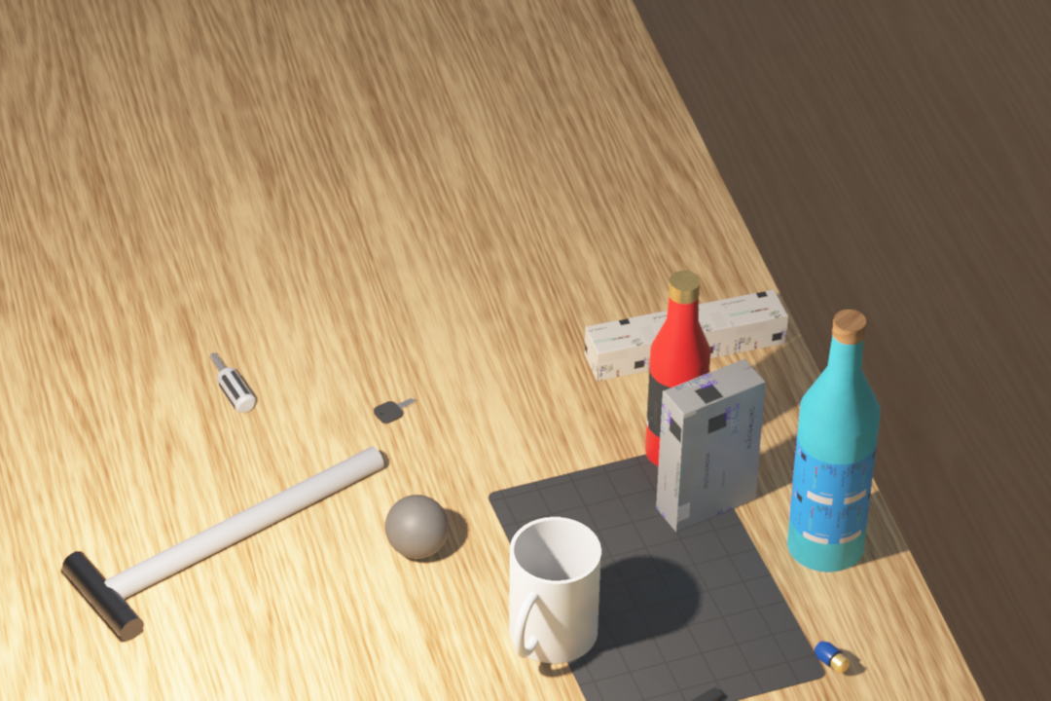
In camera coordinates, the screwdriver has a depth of 3.37 m.
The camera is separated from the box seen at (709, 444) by 3.18 m.
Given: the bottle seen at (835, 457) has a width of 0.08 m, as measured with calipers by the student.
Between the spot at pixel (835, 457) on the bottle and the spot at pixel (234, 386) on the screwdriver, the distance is 0.69 m.
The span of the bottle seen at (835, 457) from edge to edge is 0.08 m.
